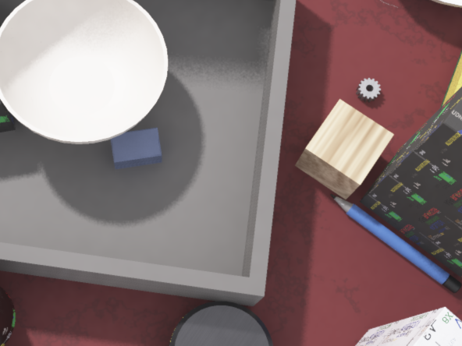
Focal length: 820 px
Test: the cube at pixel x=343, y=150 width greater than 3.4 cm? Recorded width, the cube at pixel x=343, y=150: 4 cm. Yes
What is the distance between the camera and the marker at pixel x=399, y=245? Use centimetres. 52.8 cm
